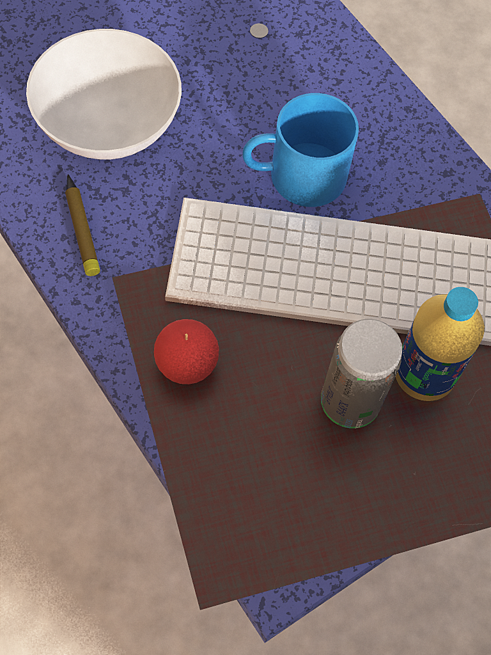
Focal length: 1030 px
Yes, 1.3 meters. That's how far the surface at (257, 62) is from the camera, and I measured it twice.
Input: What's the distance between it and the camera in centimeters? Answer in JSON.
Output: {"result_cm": 130}
